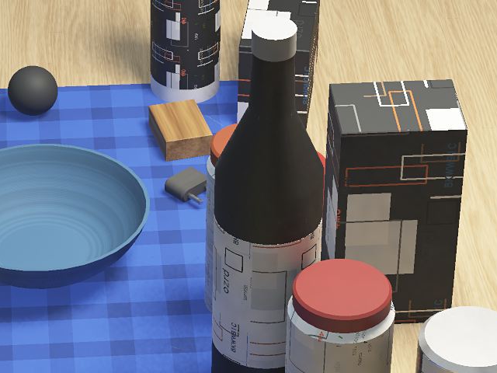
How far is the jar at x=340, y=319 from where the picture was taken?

1.58 m

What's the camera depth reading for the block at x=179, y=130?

1.96 m

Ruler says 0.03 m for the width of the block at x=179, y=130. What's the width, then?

0.03 m

